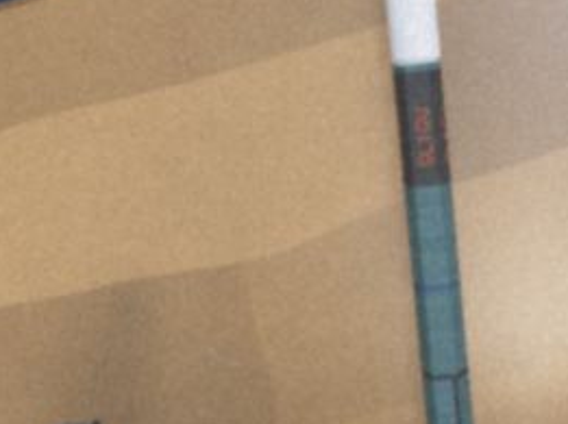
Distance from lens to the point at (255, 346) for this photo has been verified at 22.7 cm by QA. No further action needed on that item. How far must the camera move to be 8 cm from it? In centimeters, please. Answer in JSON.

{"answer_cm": 14.7}

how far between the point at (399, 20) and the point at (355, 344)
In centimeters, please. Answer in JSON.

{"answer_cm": 8.3}

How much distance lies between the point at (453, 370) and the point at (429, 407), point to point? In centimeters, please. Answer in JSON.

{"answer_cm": 1.2}

